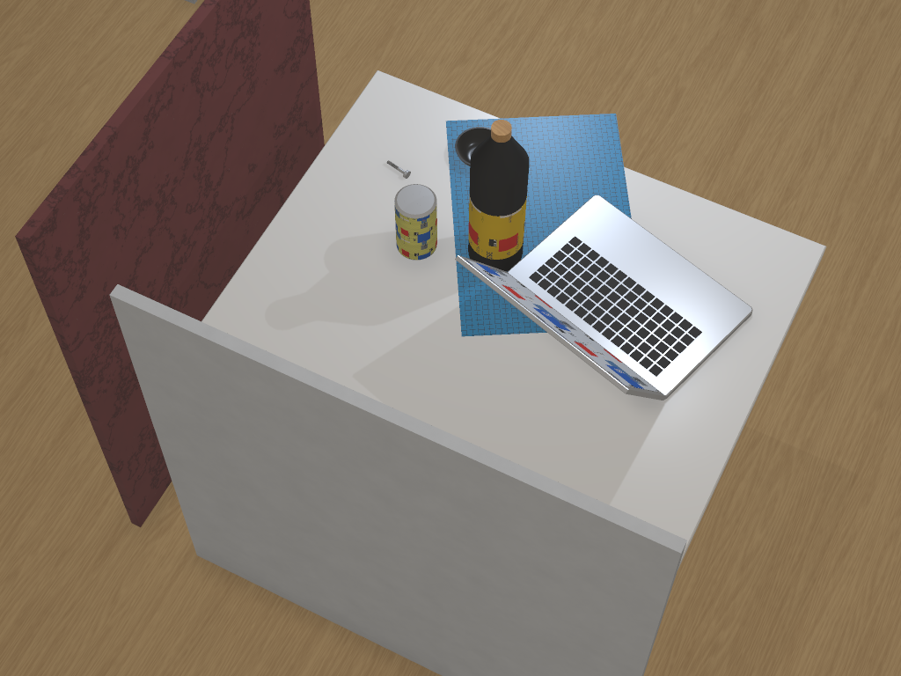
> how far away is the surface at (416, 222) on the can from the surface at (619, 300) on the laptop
0.34 m
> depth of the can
2.39 m
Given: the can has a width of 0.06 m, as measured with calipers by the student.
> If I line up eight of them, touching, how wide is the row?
0.48 m
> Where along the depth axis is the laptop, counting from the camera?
2.26 m
